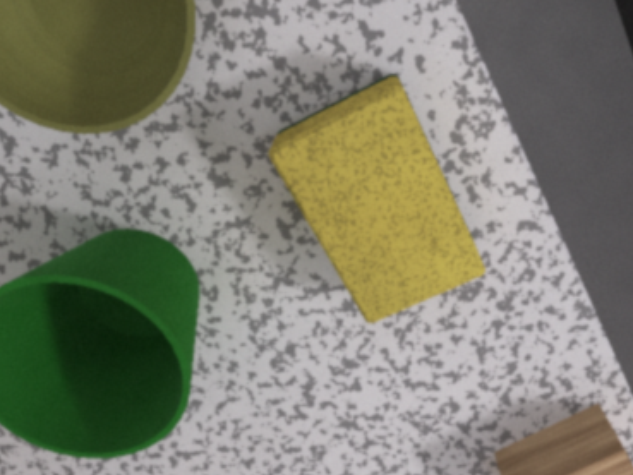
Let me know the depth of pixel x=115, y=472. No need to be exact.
Maybe 38 cm.
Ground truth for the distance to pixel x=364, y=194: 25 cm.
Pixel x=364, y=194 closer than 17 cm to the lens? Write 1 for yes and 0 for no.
0
